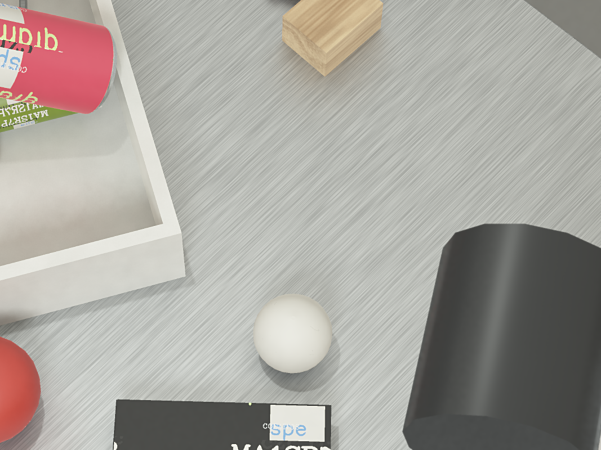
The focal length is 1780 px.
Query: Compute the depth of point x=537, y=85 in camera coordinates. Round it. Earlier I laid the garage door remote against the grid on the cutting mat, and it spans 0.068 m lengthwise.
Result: about 1.4 m
